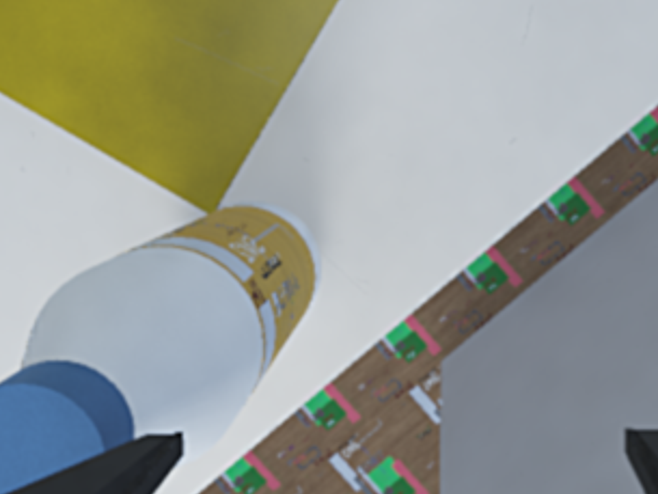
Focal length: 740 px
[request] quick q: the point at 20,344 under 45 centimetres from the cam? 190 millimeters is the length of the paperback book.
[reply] Yes
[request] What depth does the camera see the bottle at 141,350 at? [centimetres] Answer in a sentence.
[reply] The depth at the bottle at 141,350 is 17.4 centimetres.
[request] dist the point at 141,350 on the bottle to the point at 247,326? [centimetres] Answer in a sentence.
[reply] The direct distance between the point at 141,350 on the bottle and the point at 247,326 works out to 3.4 centimetres.
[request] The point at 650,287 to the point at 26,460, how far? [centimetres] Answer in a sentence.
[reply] As the crow flies, the point at 650,287 to the point at 26,460 is 81.6 centimetres.
